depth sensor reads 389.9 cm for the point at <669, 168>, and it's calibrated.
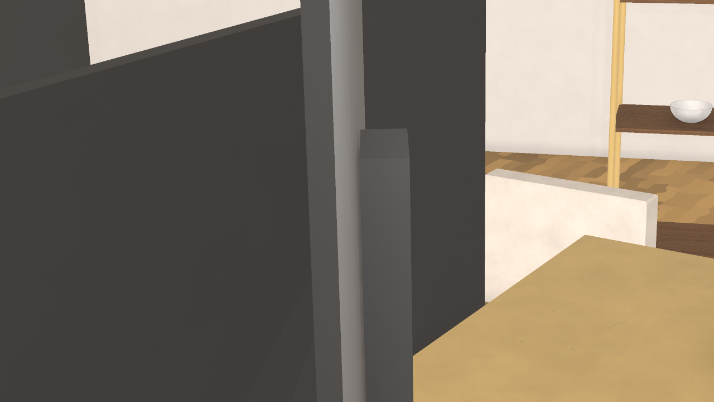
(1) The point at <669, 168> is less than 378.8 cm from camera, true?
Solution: No.
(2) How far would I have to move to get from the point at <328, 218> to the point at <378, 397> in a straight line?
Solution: 34 cm.
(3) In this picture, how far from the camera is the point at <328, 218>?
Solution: 39.8 cm.
